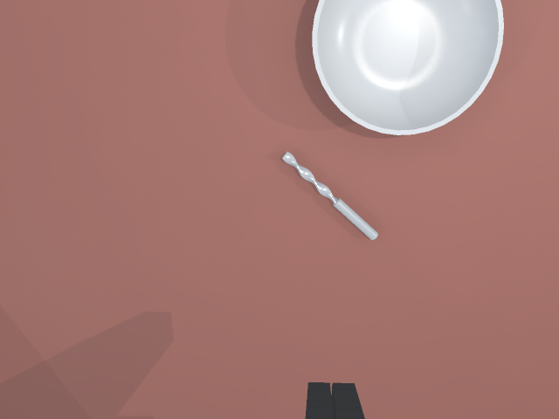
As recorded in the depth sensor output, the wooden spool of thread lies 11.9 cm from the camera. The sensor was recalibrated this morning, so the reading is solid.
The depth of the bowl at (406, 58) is 29.9 cm.
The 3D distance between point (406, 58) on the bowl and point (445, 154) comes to 7 cm.
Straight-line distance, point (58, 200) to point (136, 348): 12.5 cm.
